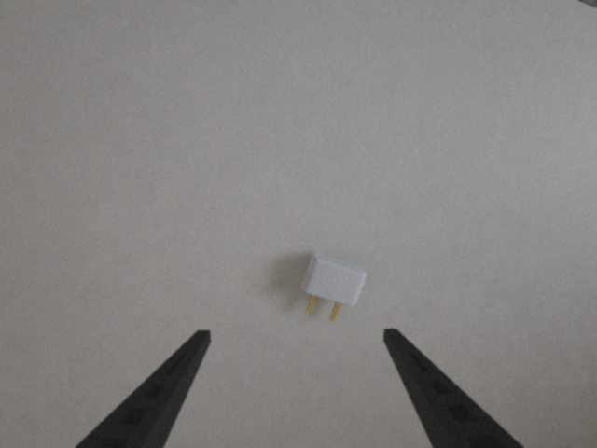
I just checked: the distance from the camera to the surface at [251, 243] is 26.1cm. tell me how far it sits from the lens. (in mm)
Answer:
The z-distance from the camera to the surface at [251, 243] is 261 millimetres.
